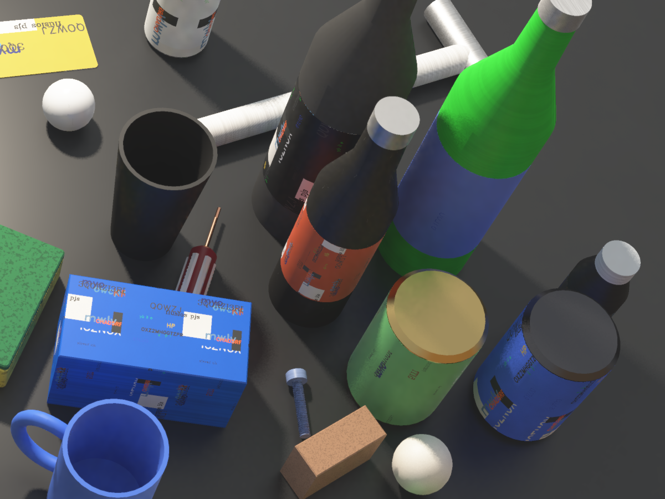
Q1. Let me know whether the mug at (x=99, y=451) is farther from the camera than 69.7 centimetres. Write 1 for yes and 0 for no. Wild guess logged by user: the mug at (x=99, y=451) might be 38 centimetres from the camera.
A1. 1

